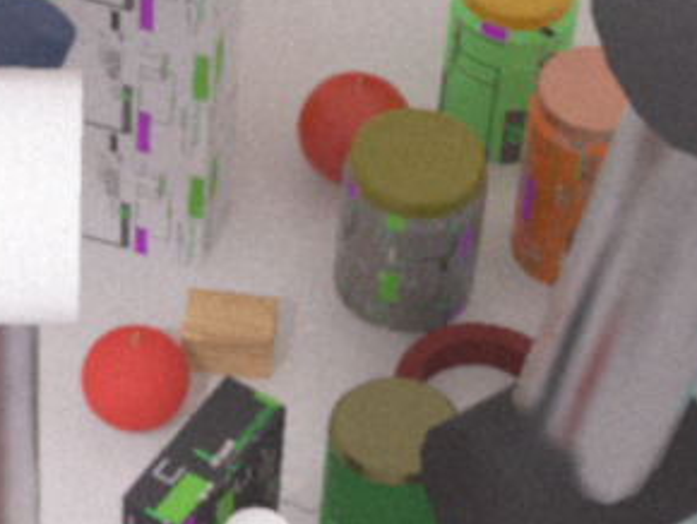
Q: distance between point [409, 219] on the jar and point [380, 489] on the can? approximately 0.2 m
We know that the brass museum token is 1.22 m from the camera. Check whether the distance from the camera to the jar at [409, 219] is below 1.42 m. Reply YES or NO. NO
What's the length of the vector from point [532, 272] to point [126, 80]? approximately 0.28 m
